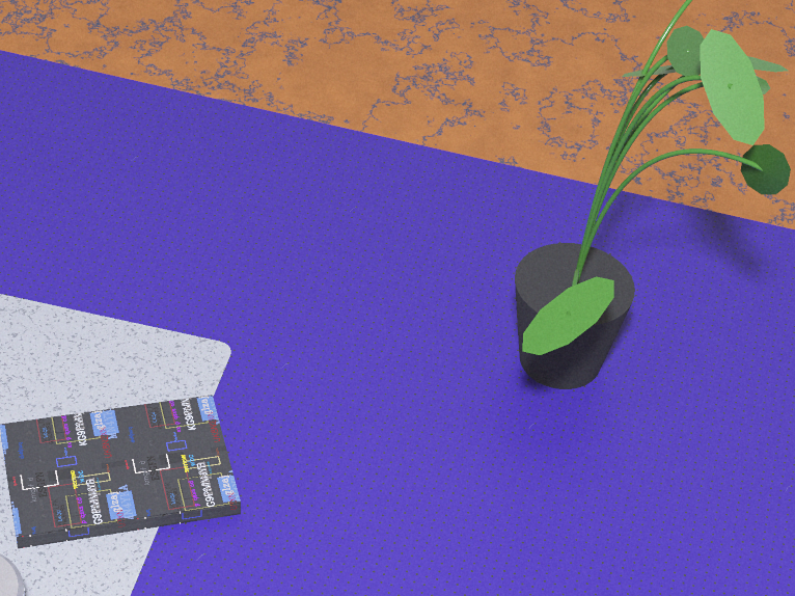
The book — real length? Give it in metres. 0.17
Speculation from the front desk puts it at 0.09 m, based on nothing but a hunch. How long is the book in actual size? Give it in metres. 0.17
